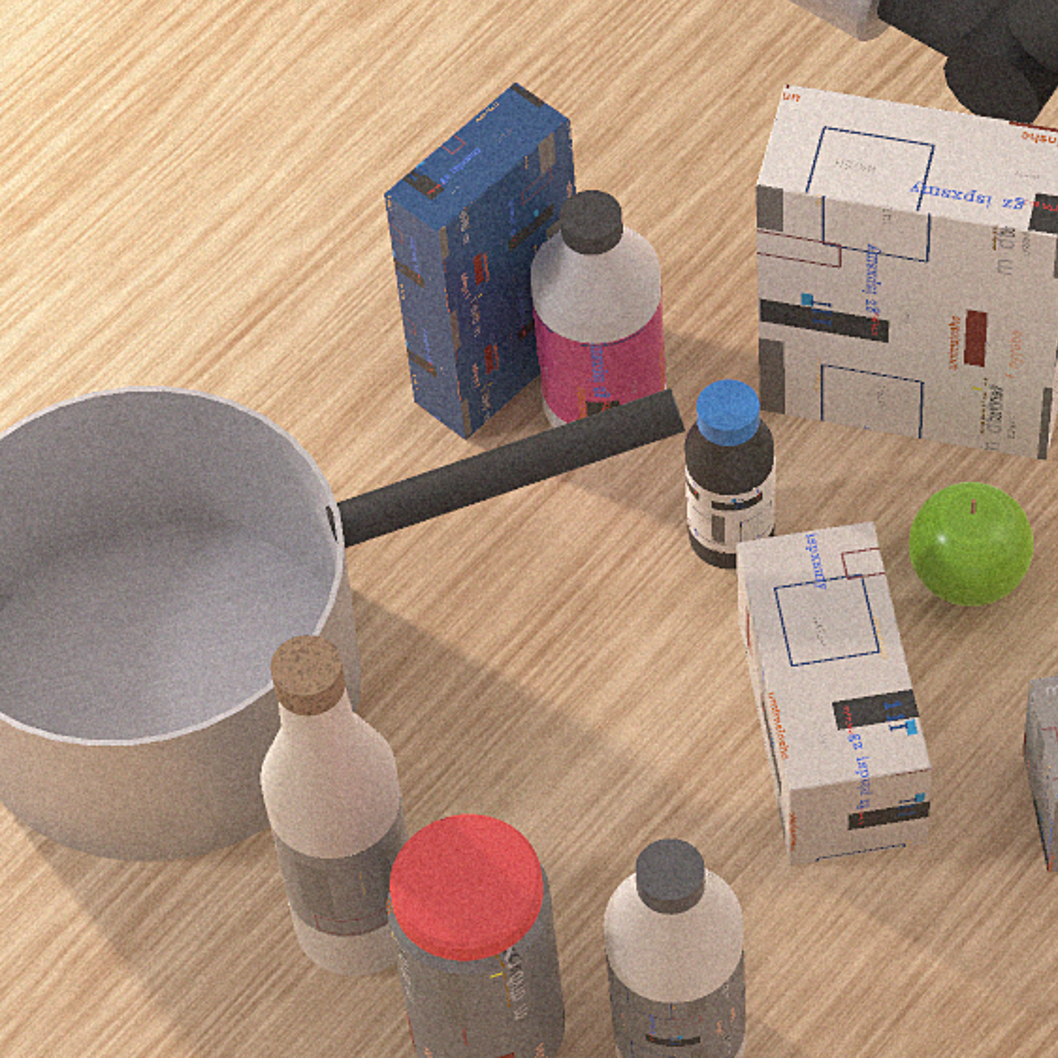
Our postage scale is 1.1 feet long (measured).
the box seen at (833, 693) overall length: 0.5 feet
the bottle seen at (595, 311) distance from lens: 6.2 feet
